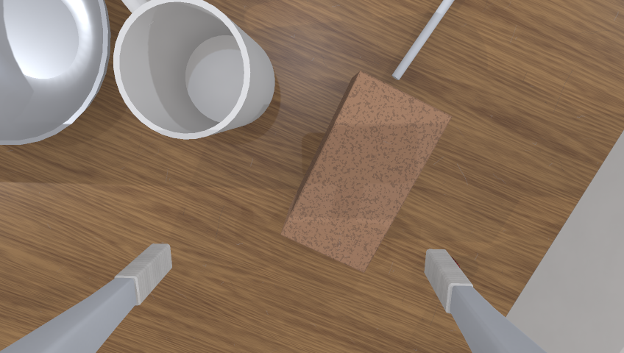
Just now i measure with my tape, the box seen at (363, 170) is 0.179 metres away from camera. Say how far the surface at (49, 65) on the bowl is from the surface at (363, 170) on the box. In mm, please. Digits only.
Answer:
216
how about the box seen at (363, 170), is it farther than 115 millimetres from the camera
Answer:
yep
